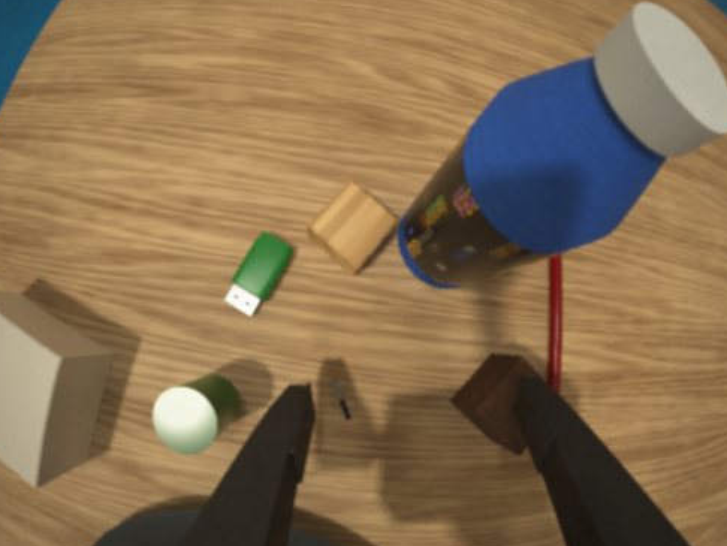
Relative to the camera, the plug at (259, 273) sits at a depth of 17.4 cm.
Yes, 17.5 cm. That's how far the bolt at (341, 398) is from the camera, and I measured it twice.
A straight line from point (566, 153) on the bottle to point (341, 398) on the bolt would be 14.2 cm long.
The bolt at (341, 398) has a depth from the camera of 17.5 cm.
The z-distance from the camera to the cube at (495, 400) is 15.4 cm.
